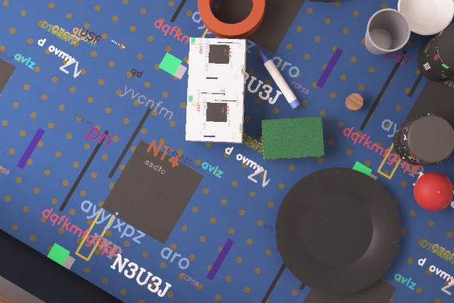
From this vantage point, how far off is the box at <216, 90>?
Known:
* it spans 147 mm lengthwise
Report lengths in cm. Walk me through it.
Physical size = 14.7 cm (your figure)
Opposite edges: (214, 142), (218, 39)
Size in pixels = sqrt((218 - 214)**2 + (142 - 39)**2) = 103 px
Focal length ~ 740 px
Depth = focal length * physical size / size in pixels = 740 * 14.7 / 103 = 105.6 cm
